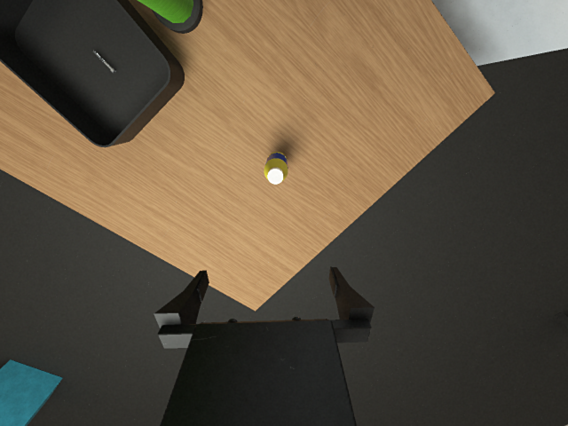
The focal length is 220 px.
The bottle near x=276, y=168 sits 42.5cm from the camera.
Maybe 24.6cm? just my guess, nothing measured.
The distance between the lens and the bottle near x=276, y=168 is 42.5cm.
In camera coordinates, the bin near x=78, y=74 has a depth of 45.1cm.
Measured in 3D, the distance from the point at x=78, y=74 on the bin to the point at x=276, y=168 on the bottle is 44.8cm.
